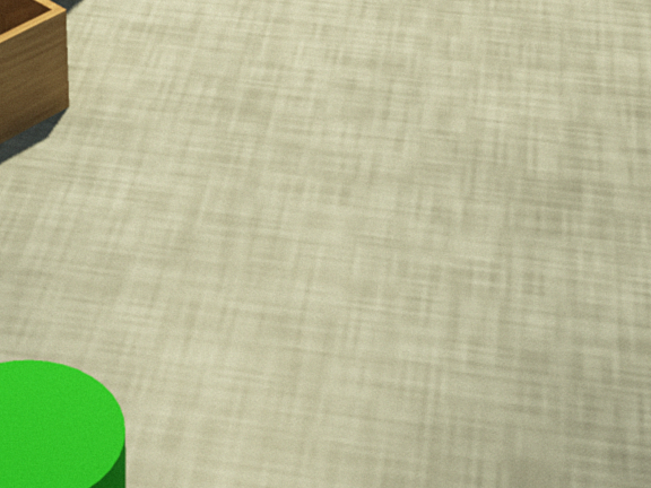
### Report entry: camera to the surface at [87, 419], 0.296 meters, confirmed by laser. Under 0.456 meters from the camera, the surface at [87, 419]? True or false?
True.

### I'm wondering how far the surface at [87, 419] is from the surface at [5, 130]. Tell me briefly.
The 3D distance between the surface at [5, 130] and the surface at [87, 419] comes to 0.333 meters.

